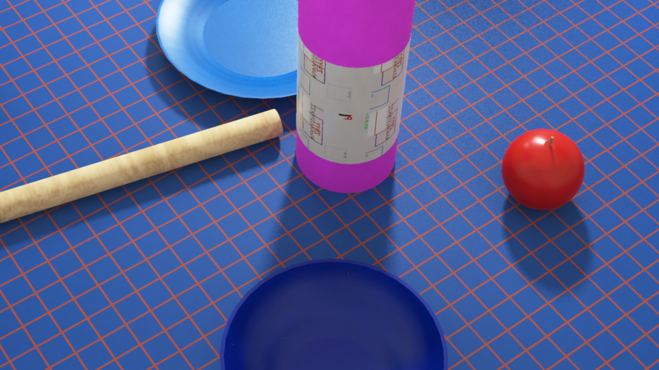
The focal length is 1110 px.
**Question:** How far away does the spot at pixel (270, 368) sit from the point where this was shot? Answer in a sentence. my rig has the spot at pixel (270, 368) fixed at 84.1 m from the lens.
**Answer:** That 84.1 m doesn't fit this picture. I'd estimate 84.1 cm.

